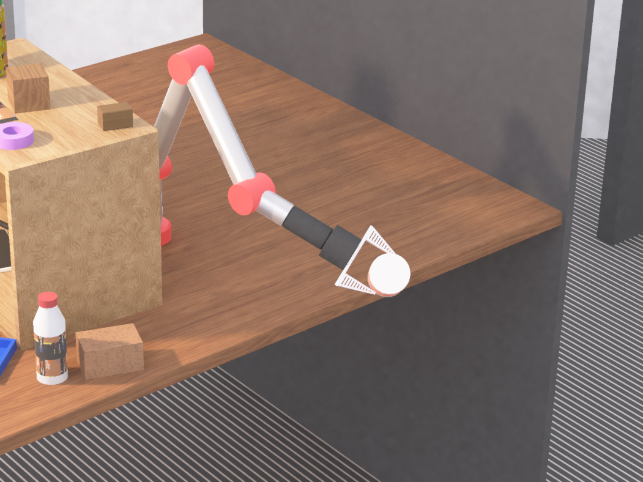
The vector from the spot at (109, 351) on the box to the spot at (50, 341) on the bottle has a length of 0.1 m.
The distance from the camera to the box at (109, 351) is 2.83 m.
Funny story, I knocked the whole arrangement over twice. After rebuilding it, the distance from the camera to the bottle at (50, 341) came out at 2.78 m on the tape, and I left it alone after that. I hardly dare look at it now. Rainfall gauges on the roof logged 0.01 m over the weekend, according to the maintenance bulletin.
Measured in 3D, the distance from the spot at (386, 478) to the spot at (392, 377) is 0.28 m.
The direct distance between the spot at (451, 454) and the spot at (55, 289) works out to 1.3 m.
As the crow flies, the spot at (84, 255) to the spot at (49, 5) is 2.98 m.
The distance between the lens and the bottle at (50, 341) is 2.78 m.
